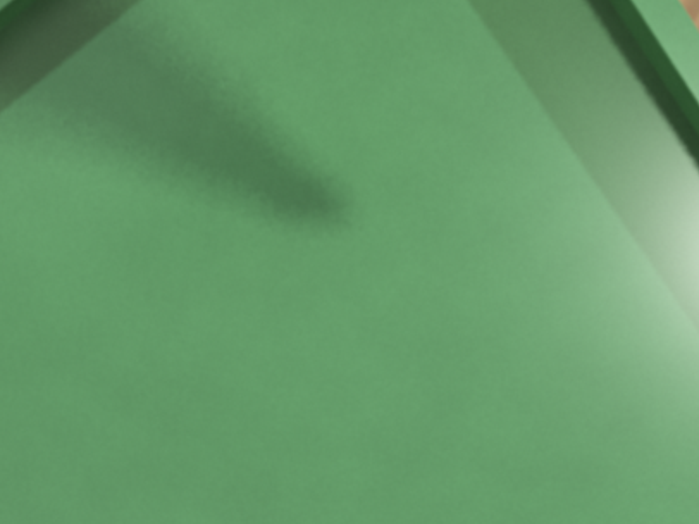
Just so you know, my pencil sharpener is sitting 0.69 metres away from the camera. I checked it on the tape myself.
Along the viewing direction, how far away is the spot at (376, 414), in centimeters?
I'd estimate 17.1 centimeters.
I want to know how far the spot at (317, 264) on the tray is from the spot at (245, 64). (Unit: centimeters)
approx 3.5 centimeters
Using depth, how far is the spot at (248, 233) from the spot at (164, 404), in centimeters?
Straight line: 3.5 centimeters.
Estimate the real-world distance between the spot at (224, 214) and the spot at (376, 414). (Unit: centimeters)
Roughly 4.5 centimeters in a straight line.
